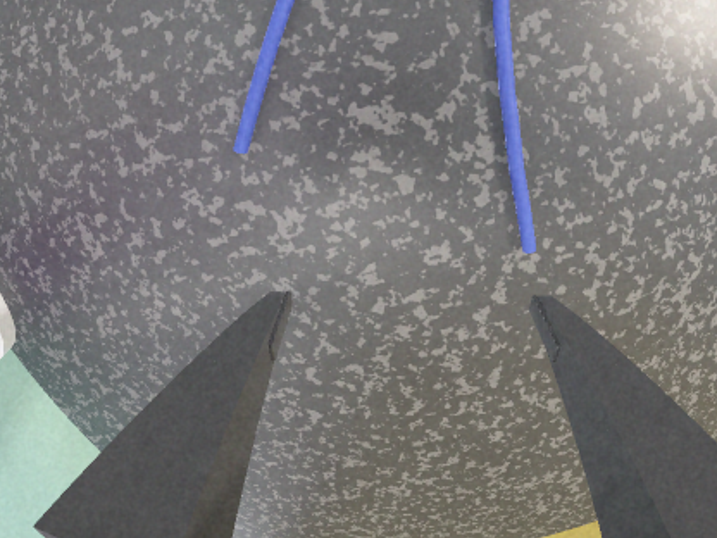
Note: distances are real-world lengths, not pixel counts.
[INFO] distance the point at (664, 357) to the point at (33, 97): 41.1 cm
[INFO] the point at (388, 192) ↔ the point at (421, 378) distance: 11.4 cm
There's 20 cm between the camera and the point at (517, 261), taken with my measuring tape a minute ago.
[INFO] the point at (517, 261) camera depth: 20 cm
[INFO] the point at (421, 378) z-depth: 24.3 cm
